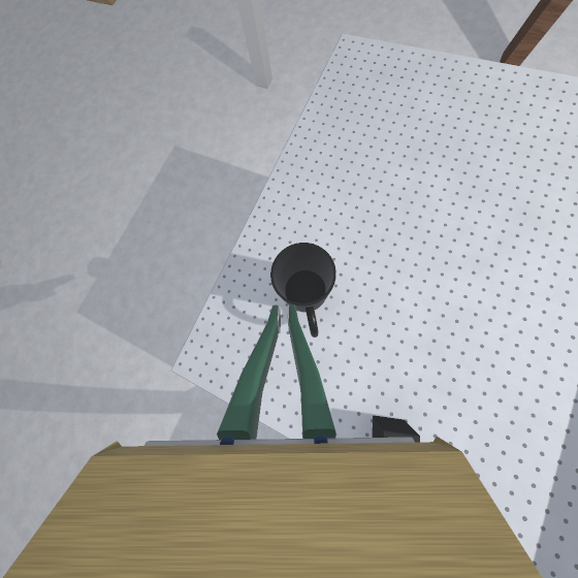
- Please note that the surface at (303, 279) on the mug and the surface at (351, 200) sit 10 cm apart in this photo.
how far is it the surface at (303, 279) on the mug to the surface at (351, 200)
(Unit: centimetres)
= 10
